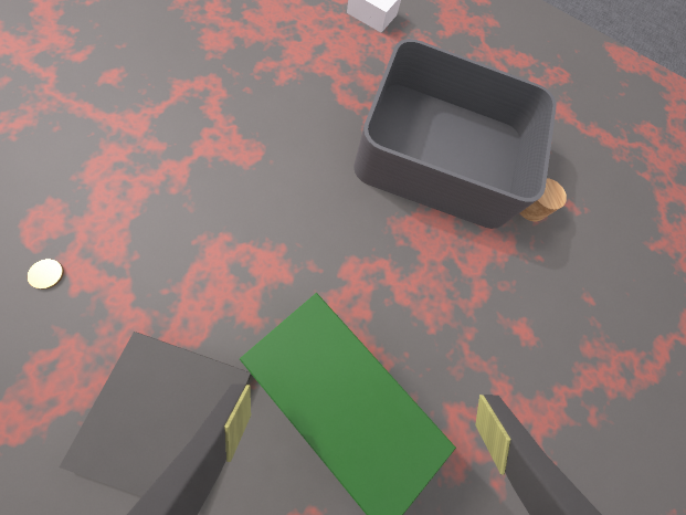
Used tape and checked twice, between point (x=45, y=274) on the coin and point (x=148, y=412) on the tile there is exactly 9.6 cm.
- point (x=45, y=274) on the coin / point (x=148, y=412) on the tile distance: 9.6 cm.
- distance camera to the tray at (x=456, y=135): 24.6 cm.
